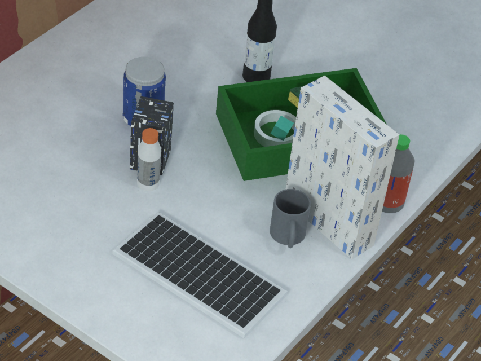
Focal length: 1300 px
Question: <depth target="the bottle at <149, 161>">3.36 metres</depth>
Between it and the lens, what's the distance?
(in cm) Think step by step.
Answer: Distance from the camera = 336.0 cm (as stated)
Answer: 336.0 cm
